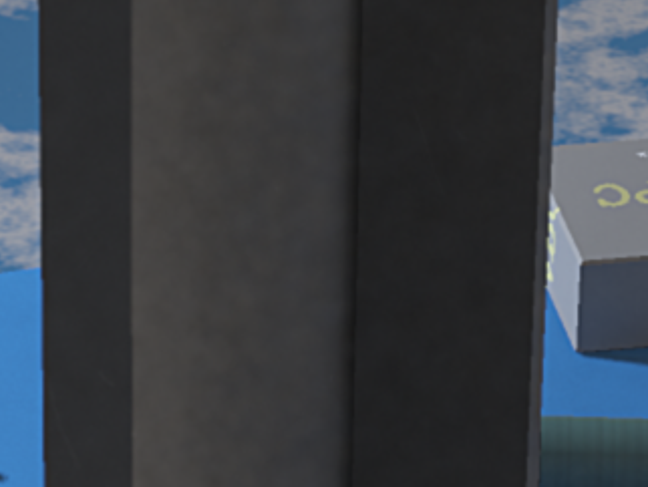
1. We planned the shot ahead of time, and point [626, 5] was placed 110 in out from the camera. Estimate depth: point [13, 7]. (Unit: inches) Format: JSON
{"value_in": 109.5}
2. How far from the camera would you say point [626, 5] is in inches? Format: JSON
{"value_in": 110}
